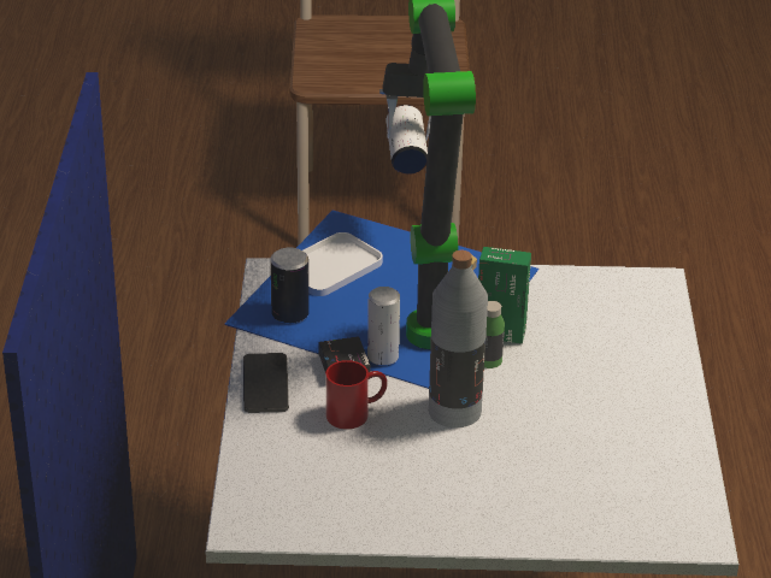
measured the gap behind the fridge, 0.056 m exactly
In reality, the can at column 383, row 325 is 0.05 m wide.
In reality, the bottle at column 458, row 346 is 0.08 m wide.
